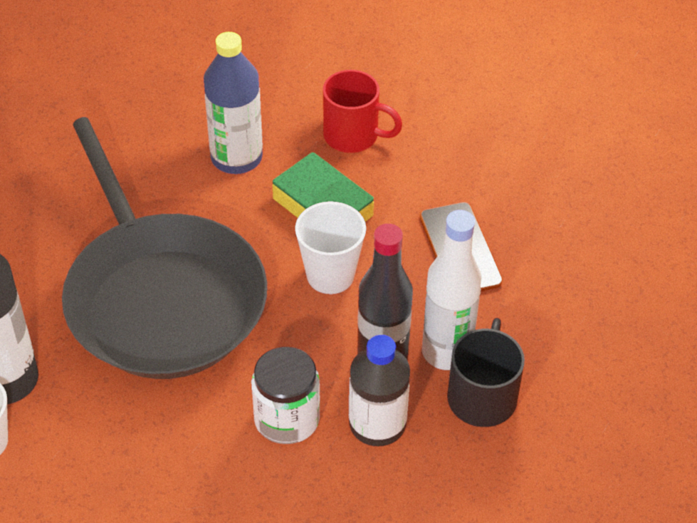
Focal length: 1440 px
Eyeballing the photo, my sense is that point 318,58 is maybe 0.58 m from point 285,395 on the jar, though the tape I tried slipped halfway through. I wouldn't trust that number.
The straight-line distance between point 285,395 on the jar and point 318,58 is 0.64 m.
